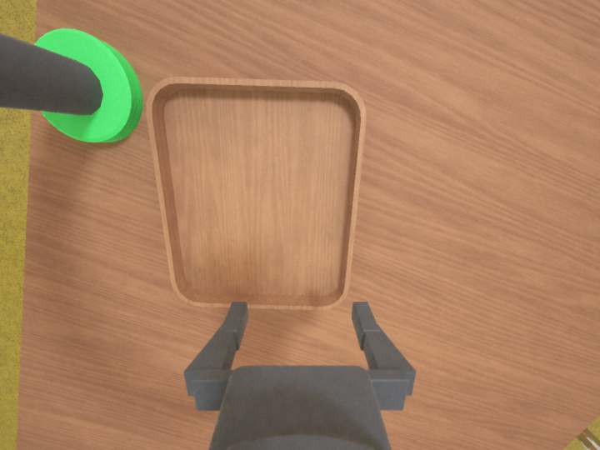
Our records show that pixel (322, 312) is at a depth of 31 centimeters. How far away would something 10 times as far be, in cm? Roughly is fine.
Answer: It works out to 310 centimeters.
